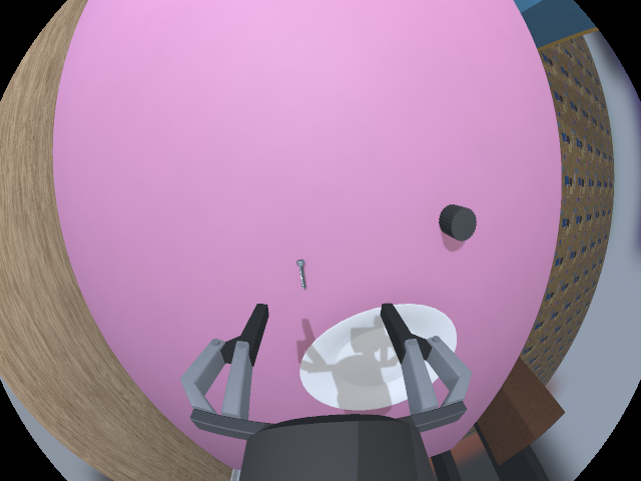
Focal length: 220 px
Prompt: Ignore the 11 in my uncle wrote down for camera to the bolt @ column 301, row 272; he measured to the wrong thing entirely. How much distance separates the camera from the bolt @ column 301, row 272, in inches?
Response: 9.4 in.

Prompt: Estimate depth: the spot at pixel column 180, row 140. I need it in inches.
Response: 7.8 in.

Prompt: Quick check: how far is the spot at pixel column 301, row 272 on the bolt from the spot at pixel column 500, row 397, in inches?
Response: 53.3 in.

